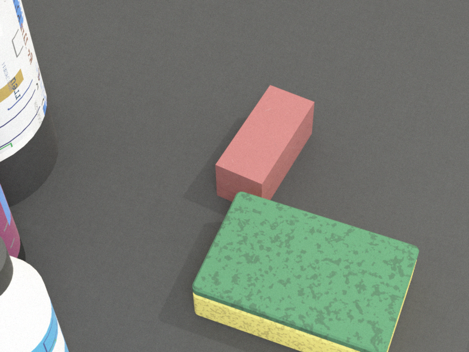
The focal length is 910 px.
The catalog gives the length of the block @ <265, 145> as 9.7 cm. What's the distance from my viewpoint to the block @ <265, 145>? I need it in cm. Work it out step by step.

Actual size ~ 9.7 cm (your figure)
Edges: (231, 201), (297, 95)
Size in pixels = sqrt((297 - 231)**2 + (201 - 95)**2) = 125 px
Depth = focal length * actual size / size in pixels = 910 * 9.7 / 125 = 70.6 cm
